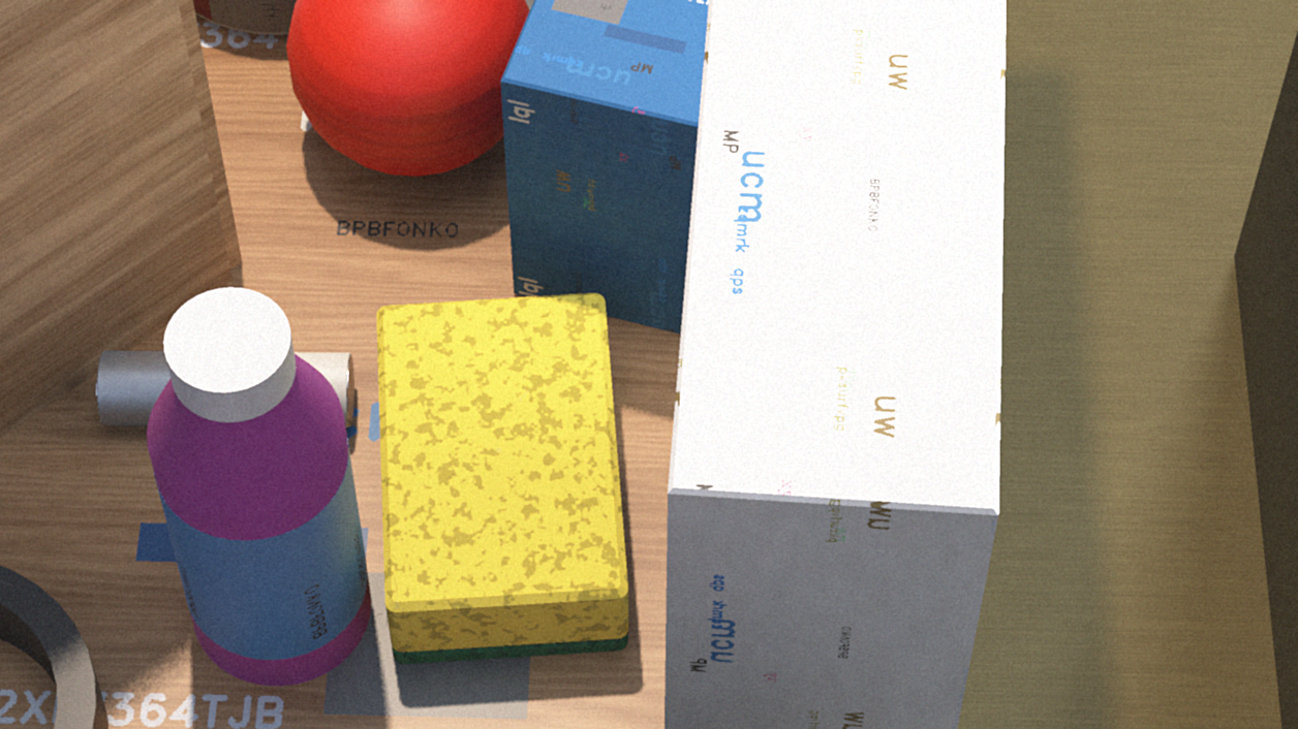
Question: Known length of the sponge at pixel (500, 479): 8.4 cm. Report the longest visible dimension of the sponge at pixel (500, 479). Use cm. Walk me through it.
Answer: Real size ≈ 8.4 cm, as given
Answer: 8.4 cm
